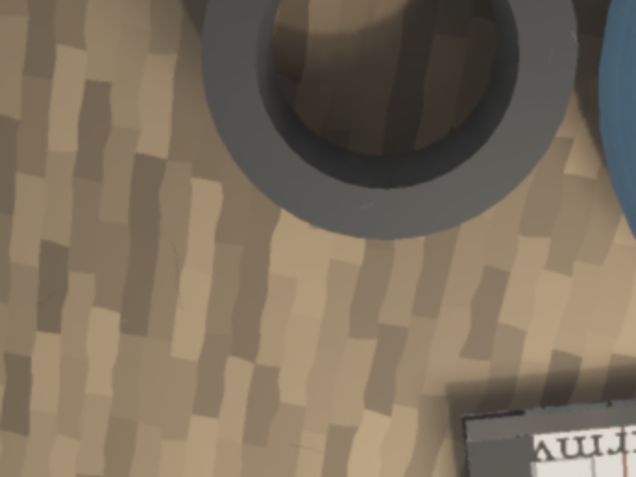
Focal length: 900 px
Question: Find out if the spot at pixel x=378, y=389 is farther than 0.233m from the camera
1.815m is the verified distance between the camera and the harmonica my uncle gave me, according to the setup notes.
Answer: Yes

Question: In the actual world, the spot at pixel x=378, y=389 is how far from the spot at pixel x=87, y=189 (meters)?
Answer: Roughly 0.132m

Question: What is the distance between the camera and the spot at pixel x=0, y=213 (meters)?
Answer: Roughly 0.333m

